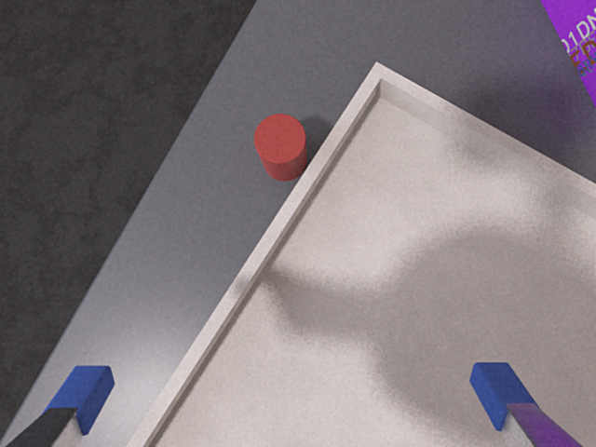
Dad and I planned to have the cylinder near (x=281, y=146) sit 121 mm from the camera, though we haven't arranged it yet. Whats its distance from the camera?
Roughly 154 mm from the viewpoint.
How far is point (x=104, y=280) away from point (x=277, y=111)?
118 mm
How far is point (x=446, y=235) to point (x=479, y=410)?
Close to 77 mm.
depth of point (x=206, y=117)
188 mm.
